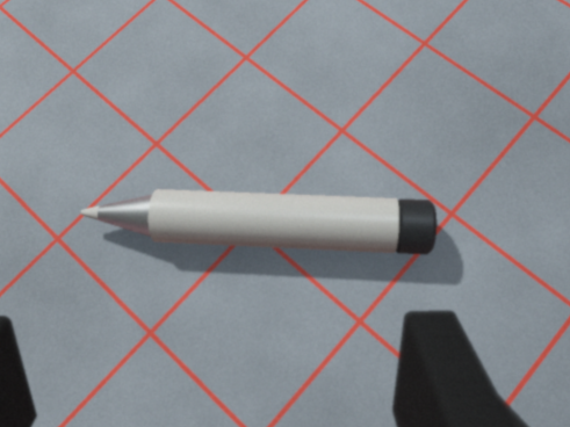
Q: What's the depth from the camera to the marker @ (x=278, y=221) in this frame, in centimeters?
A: 13.2 cm, roughly.
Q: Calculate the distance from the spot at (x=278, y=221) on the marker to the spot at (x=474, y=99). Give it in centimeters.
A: It comes to 7.2 cm.
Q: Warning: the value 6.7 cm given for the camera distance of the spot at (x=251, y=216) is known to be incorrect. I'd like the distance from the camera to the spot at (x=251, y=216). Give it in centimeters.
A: Its depth is about 13.2 cm.
